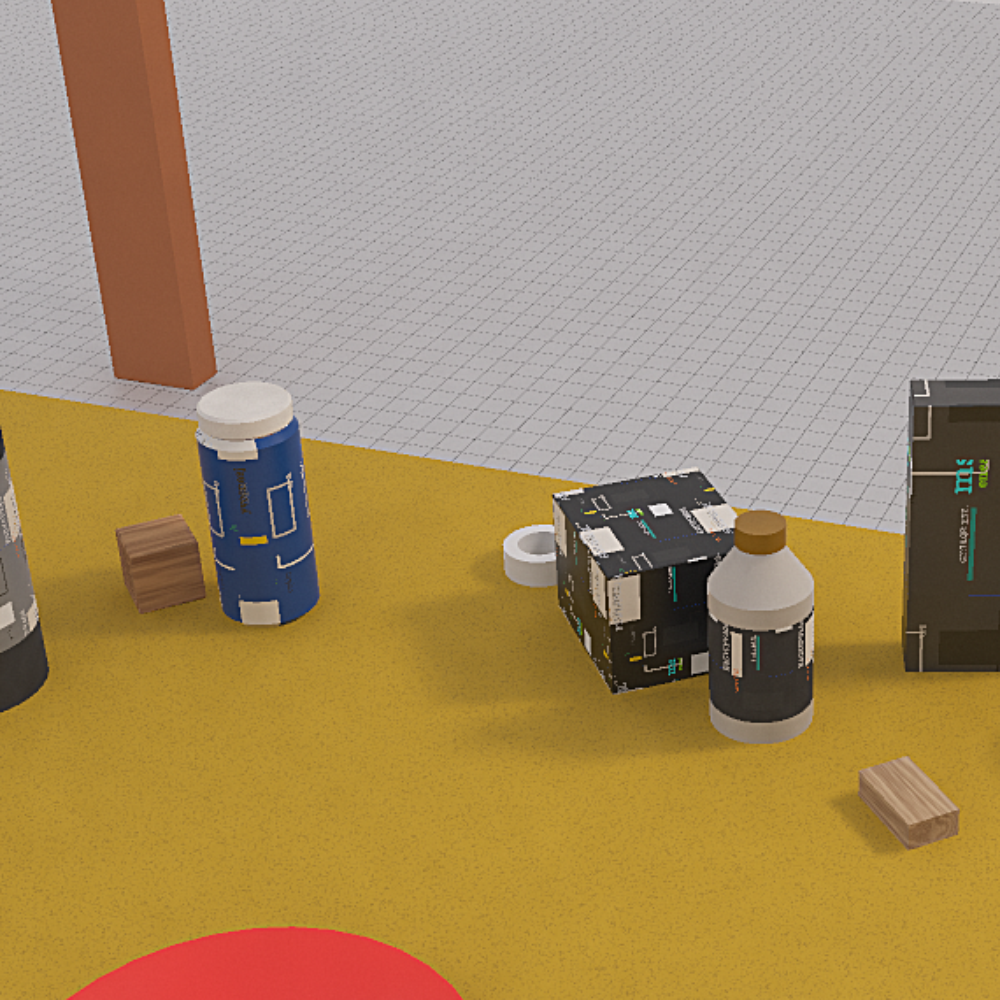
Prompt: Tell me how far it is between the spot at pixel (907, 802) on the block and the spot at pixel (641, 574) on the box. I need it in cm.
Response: The distance is about 21.4 cm.

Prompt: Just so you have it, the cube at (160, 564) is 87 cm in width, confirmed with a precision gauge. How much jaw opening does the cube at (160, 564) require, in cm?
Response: About 4.9 cm, going by the photo. Is 87 cm a typo?

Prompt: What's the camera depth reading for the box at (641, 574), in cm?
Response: It's about 119.2 cm away.

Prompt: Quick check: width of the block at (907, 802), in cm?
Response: 3.5 cm wide.

